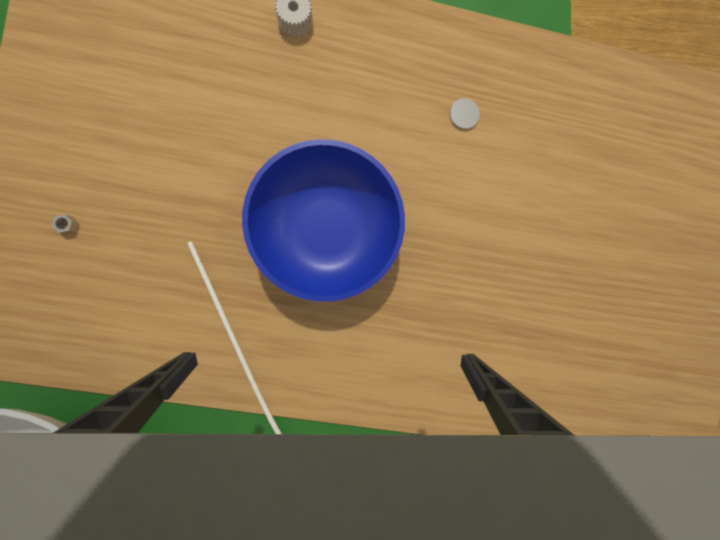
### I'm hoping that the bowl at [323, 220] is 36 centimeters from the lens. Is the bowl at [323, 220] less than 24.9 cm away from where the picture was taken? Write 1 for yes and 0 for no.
1

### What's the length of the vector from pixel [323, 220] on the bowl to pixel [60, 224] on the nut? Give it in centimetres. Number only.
15.6

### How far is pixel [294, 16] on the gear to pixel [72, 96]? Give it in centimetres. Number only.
14.3

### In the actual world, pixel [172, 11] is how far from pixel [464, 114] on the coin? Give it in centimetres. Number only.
19.5

